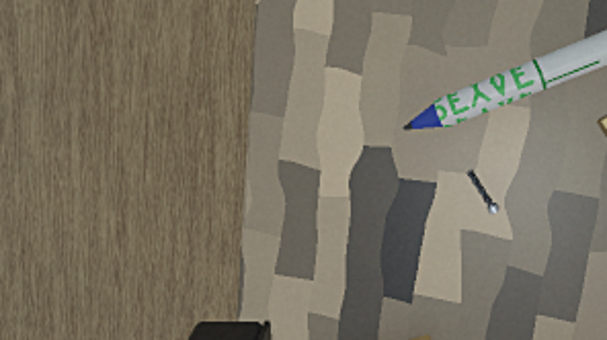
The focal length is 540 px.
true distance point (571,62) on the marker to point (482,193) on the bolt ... 60 mm
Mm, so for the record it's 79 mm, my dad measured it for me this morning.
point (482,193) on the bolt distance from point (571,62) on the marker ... 79 mm
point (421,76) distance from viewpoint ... 278 mm
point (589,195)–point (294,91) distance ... 167 mm
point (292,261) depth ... 319 mm
